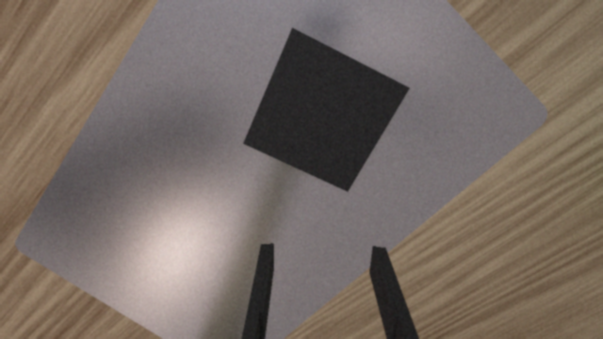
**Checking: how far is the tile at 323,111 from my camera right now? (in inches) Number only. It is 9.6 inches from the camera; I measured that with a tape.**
9.6

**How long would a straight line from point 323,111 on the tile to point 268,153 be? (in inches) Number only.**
2.1

